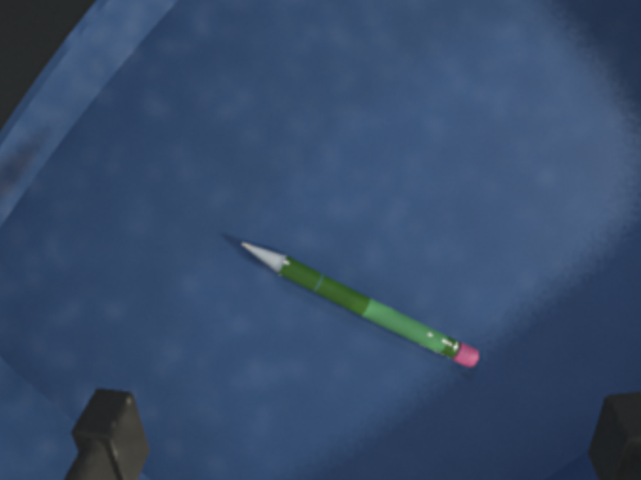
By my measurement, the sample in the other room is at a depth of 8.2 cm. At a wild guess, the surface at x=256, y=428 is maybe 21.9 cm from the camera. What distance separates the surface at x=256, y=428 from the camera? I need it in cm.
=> Around 24.2 cm.
